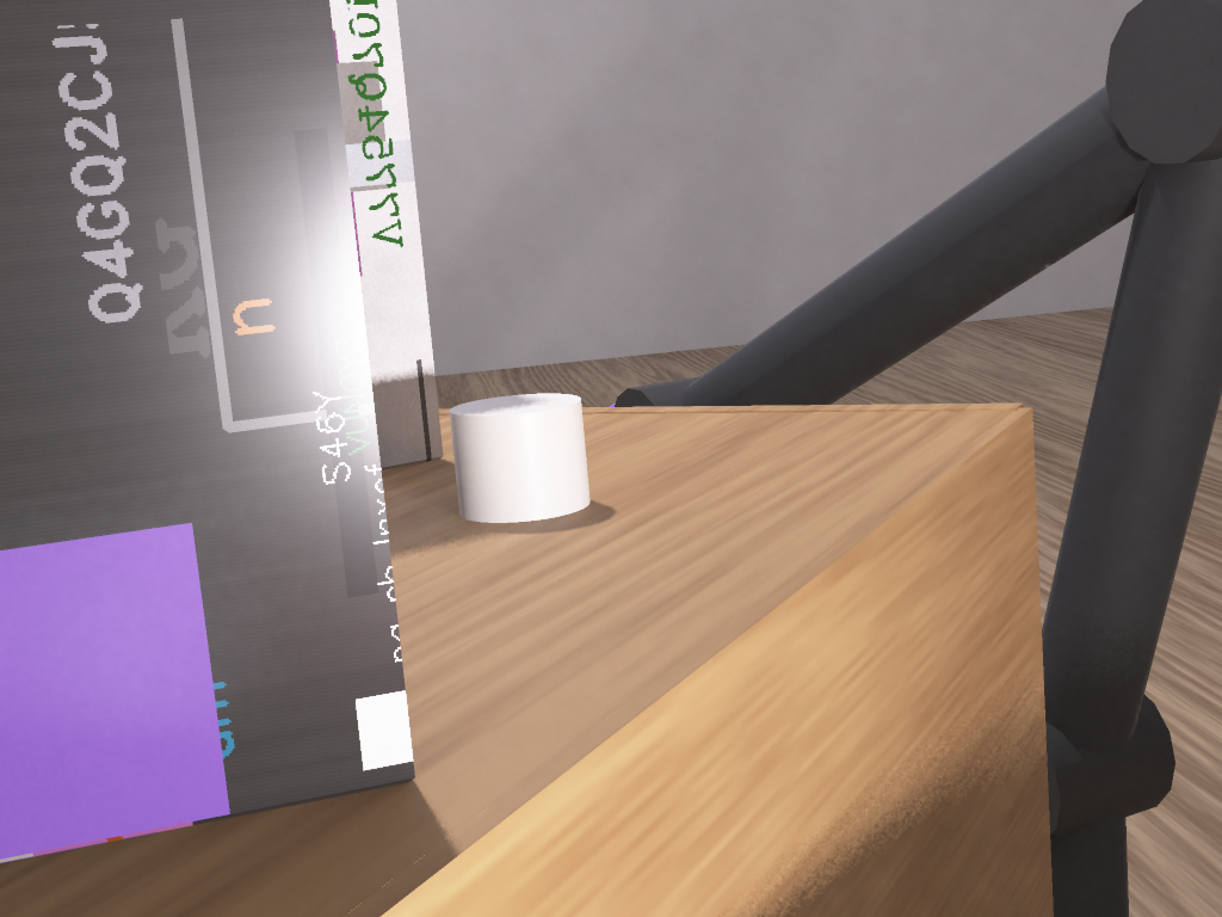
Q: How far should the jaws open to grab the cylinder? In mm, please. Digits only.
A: 28
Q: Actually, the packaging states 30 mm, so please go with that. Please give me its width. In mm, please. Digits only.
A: 30
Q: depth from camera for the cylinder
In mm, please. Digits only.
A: 395
